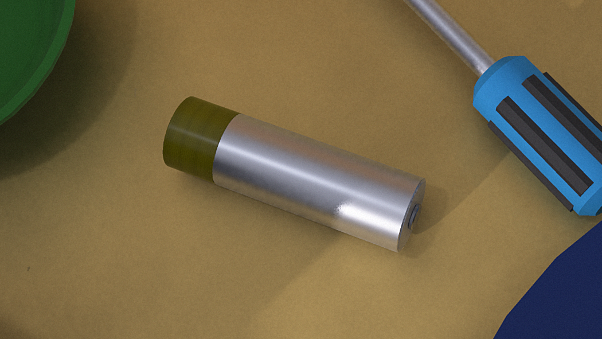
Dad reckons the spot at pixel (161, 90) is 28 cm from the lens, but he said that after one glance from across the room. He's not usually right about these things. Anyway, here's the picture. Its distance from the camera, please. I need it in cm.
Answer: 32.4
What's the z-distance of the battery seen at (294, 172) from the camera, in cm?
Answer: 28.8
